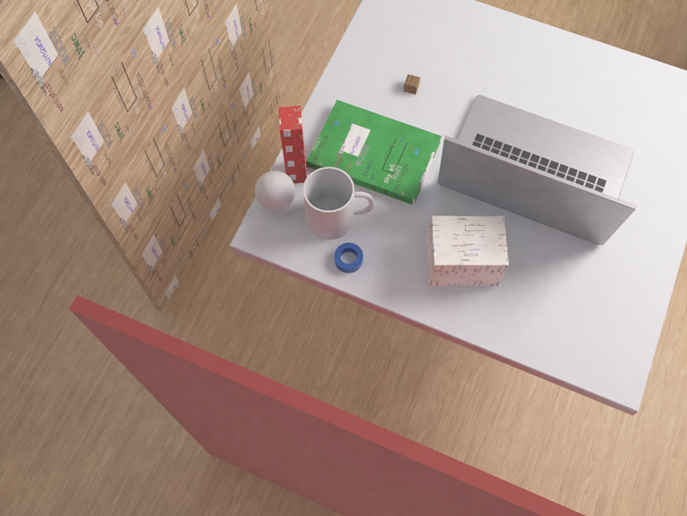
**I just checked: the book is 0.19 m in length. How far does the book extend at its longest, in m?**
0.19m

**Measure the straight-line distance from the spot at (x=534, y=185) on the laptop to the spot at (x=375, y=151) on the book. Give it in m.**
0.28m

